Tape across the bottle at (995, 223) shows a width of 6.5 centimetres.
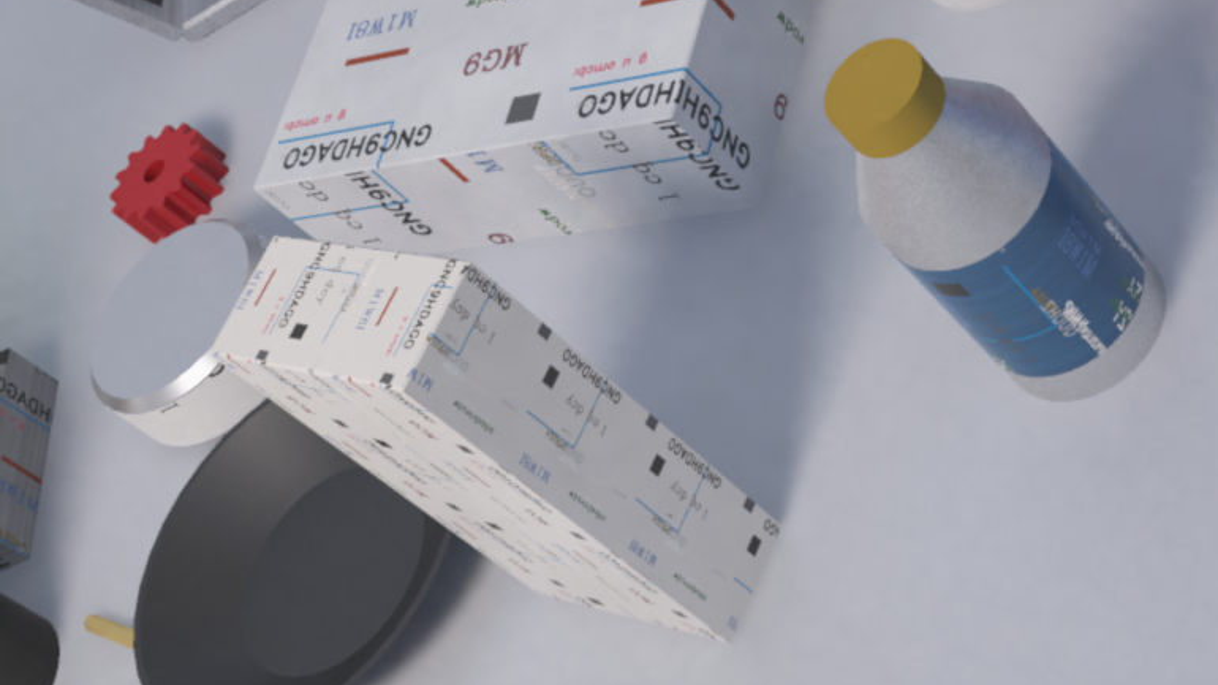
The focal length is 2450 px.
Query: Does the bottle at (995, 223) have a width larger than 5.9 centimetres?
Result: yes
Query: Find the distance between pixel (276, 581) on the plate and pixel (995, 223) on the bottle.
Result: It comes to 40.8 centimetres.
